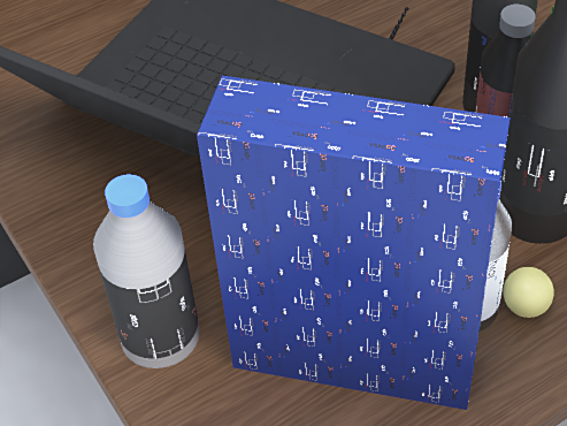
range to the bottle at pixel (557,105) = 87.3 cm
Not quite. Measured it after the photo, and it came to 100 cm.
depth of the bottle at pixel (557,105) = 100 cm
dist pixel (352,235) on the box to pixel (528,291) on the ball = 26.4 cm
